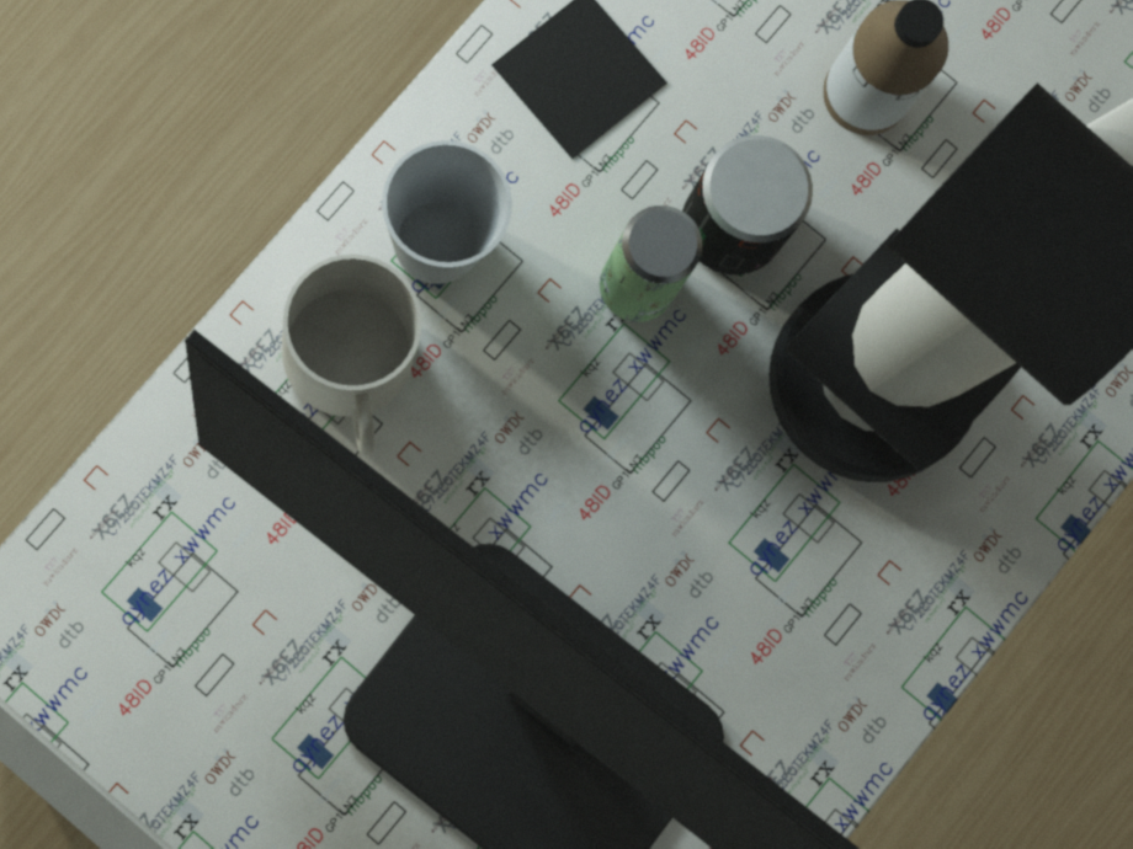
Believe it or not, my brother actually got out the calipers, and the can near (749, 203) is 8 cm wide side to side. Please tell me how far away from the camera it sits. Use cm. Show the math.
Physical size = 8.0 cm (given)
Edge pixels: (701, 175), (790, 235)
Apparent size = sqrt((790 - 701)^2 + (235 - 175)^2) = 107 px
Focal length ≈ 2830 px
Distance = focal length * physical size / apparent size = 2830 * 8.0 / 107 = 211.6 cm
